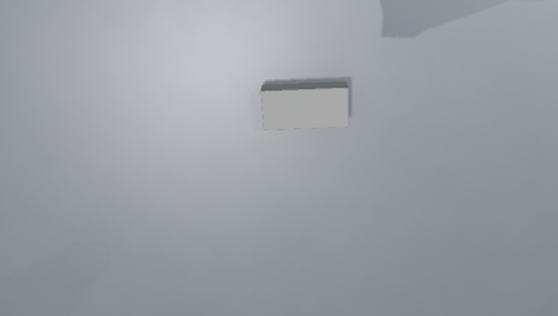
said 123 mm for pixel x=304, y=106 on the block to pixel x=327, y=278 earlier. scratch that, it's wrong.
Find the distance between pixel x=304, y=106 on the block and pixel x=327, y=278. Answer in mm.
About 147 mm
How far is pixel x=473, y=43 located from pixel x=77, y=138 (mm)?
About 265 mm
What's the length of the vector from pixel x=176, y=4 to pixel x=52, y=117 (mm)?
About 114 mm
